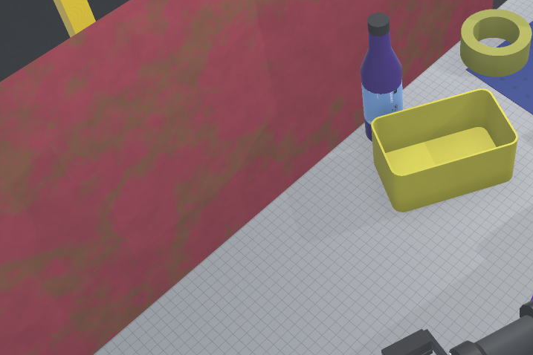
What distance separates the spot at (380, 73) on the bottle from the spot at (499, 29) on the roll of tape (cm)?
33 centimetres.

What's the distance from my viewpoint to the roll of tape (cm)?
132.2 centimetres.

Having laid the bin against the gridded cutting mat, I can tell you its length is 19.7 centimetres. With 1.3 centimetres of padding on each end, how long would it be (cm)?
22.3 centimetres.

